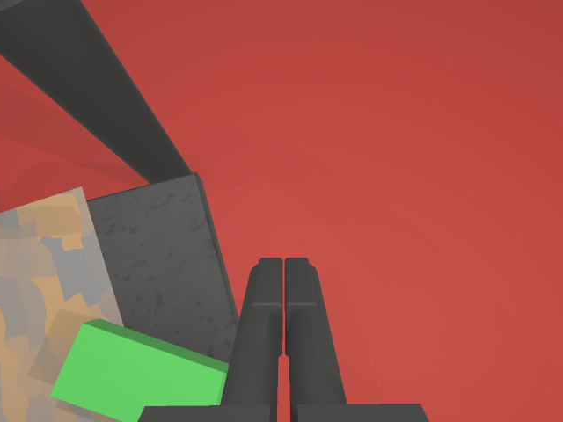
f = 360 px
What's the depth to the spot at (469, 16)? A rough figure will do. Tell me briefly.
42 inches, roughly.
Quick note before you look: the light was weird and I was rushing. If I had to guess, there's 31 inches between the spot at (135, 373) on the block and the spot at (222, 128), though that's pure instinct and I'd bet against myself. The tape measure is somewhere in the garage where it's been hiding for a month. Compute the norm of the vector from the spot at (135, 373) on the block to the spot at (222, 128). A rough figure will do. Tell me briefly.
Straight line: 32 inches.
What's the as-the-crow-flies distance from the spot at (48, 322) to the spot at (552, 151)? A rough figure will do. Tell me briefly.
Around 48 inches, point to point.
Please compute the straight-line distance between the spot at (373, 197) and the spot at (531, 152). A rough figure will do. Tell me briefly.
Just about 19 inches.
